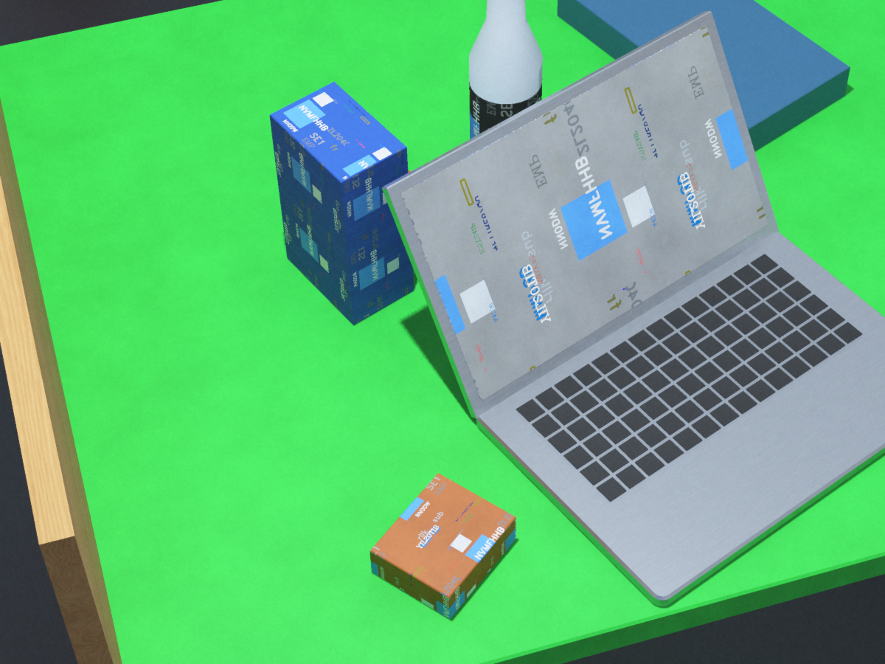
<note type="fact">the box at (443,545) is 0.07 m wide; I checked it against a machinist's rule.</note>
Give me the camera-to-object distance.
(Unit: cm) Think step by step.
True size ≈ 7.0 cm (as stated)
Edges: (404, 512), (483, 577)
Size in pixels = √((483 − 404)² + (577 − 512)²) = 102 px
Focal length ≈ 1860 px
Depth = focal length × true size ÷ size in pixels = 1860 × 7.0 ÷ 102 = 127.6 cm
